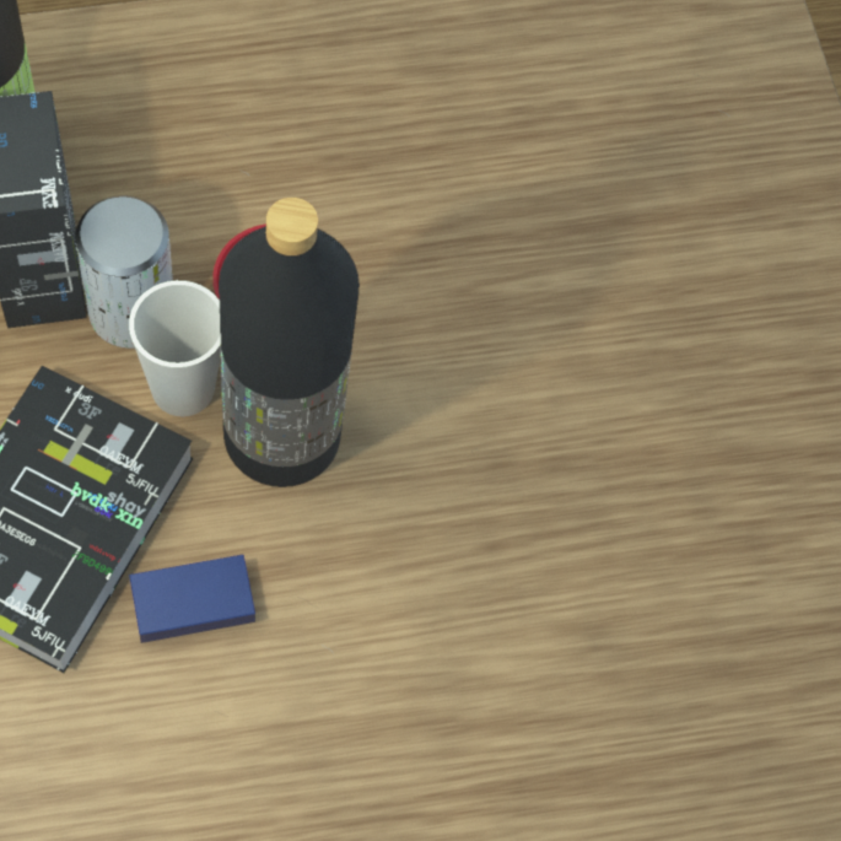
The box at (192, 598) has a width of 1.9 inches.
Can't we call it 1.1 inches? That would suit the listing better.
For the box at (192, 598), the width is 1.9 inches.
